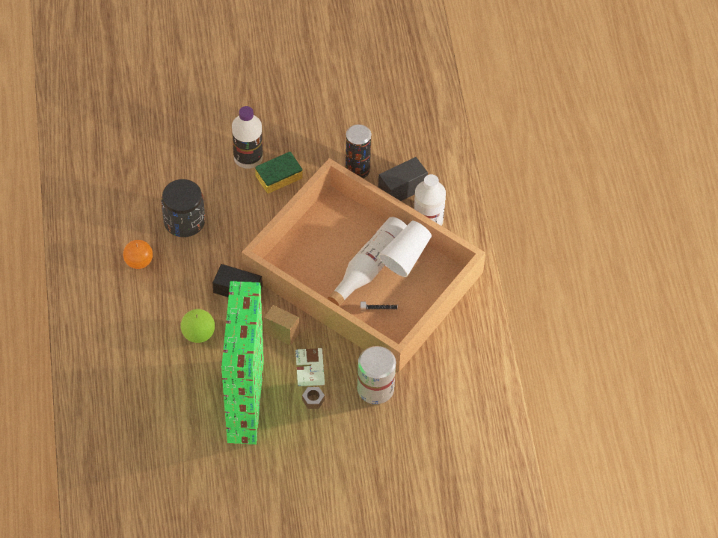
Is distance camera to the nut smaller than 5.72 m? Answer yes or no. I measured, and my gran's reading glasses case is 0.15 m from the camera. Yes.
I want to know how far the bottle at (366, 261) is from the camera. About 4.11 m.
